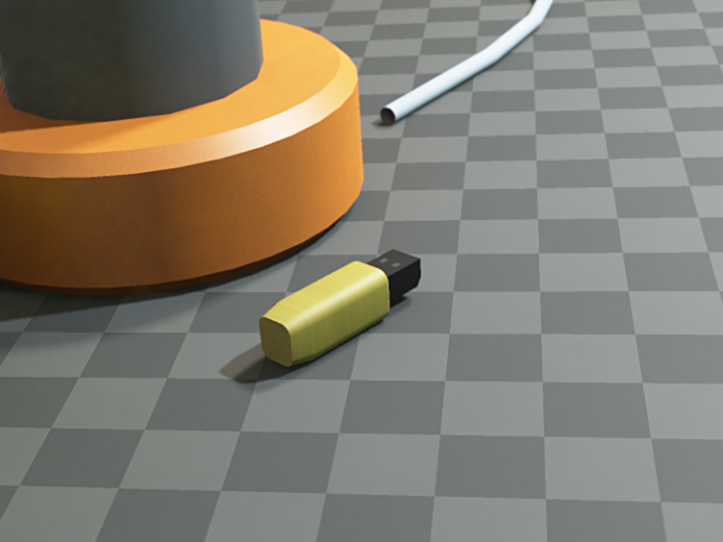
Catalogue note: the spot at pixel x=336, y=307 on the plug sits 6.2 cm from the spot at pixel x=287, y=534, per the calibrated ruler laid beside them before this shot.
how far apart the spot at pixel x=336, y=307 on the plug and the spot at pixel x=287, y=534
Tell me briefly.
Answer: From what you told me, 6.2 cm.
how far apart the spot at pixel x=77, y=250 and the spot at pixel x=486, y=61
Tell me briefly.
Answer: 17.9 cm
